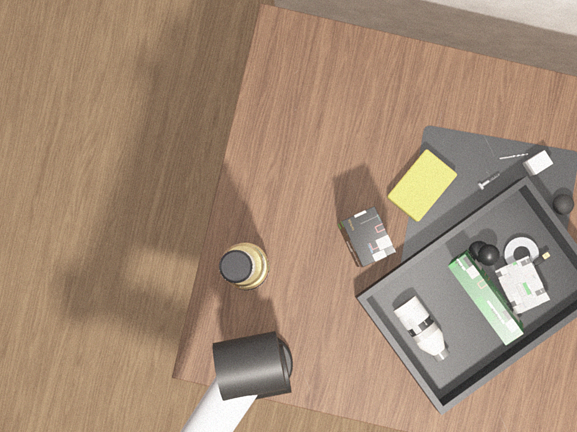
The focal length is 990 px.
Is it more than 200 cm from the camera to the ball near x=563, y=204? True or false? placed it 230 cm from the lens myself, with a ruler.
true
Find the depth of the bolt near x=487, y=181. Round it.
Depth: 234 cm.
